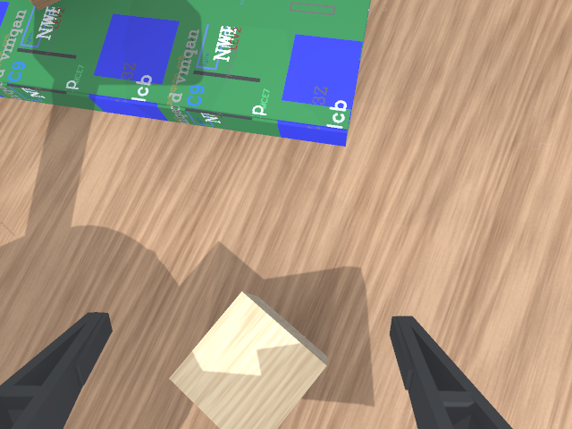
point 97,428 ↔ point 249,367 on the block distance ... 6.6 centimeters
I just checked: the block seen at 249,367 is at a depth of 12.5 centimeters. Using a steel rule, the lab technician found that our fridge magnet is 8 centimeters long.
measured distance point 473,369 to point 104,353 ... 13.1 centimeters
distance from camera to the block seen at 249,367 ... 12.5 centimeters
